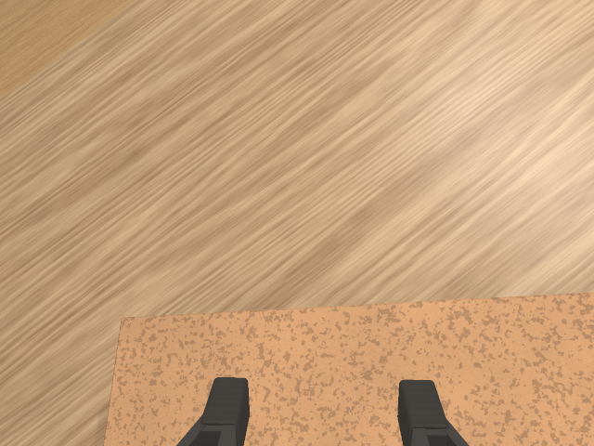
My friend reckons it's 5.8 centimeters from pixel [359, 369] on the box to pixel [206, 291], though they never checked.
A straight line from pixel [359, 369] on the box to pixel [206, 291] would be 11.2 centimeters long.
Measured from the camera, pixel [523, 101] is 27.9 centimeters away.
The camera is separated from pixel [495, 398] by 18.4 centimeters.
